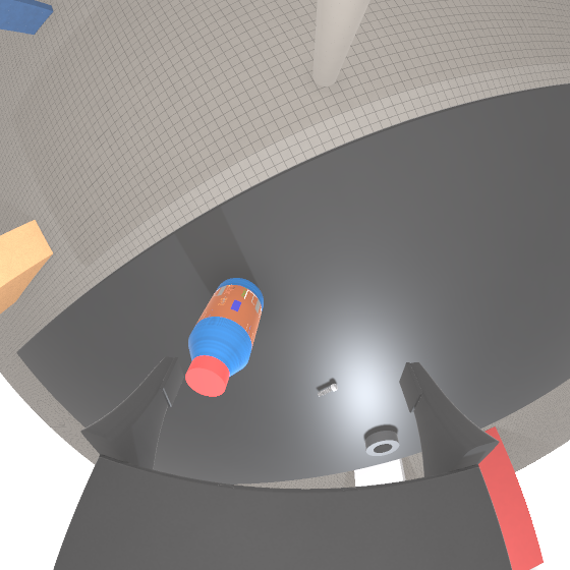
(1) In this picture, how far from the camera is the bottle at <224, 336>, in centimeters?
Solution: 19.6 cm
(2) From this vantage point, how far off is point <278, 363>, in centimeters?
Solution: 32 cm
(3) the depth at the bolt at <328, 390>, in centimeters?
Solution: 32.8 cm
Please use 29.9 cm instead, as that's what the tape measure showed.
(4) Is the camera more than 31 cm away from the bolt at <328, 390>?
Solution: no
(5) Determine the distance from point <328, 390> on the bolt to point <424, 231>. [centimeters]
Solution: 20.1 cm
